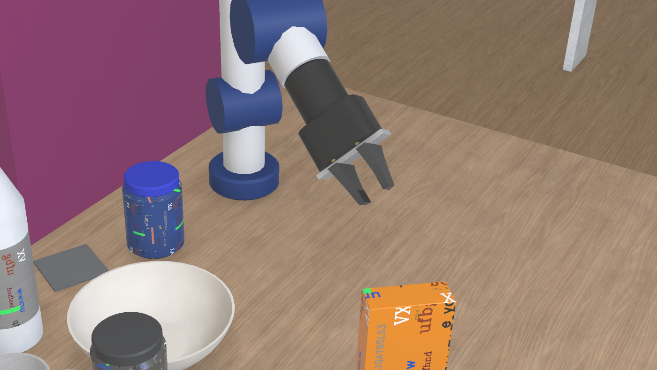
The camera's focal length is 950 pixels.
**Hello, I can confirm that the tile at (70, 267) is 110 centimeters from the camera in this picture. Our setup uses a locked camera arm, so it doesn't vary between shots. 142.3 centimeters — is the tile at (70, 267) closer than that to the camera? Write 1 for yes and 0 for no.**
1

